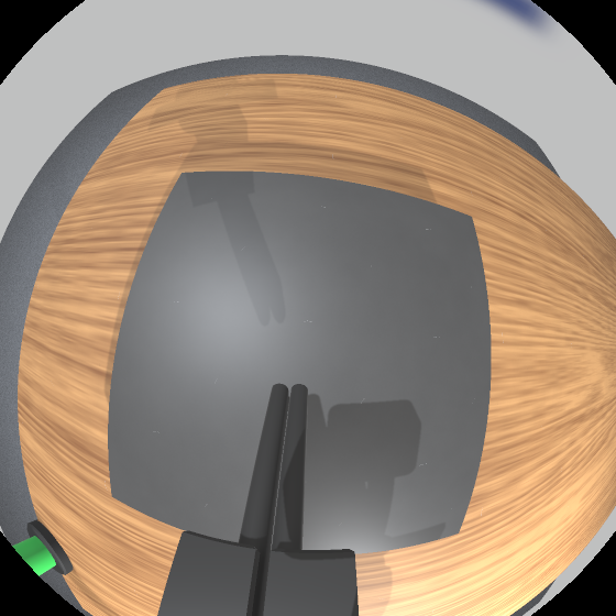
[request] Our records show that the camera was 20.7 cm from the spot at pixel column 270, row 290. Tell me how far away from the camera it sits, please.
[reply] 20.7 cm
